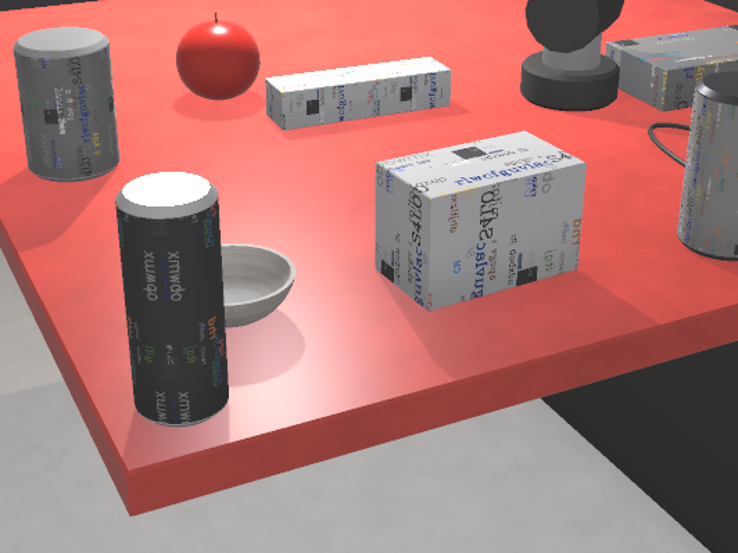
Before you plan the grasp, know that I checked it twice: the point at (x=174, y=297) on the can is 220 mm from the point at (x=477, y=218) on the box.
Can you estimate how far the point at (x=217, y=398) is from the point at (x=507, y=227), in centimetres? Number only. 22.4
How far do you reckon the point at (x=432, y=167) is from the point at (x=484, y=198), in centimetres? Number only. 4.4
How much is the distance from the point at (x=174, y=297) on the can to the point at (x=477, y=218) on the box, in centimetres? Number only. 22
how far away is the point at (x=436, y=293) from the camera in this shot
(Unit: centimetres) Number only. 74.7
